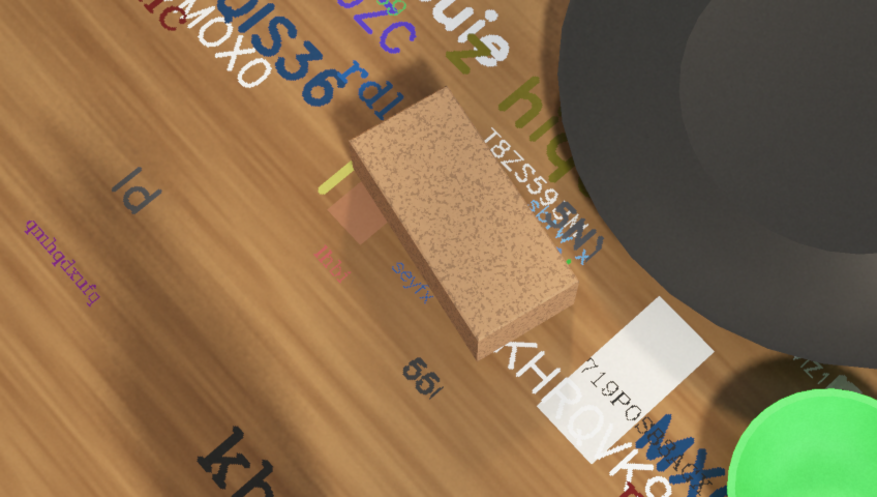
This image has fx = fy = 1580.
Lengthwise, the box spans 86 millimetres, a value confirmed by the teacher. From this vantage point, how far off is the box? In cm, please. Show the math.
True size ≈ 8.6 cm, as given
Endpoints: (395, 114), (532, 327)
Apparent size = sqrt((532 - 395)^2 + (327 - 114)^2) = 253 px
Distance = focal length * true size / apparent size = 1580 * 8.6 / 253 = 53.7 cm
